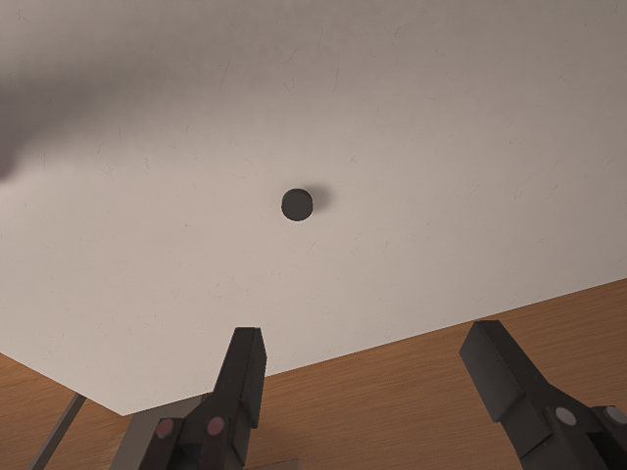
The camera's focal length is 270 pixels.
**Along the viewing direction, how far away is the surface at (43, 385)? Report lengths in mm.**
1529 millimeters

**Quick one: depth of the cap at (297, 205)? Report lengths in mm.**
268 millimeters

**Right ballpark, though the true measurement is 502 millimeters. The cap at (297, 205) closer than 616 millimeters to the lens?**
Yes

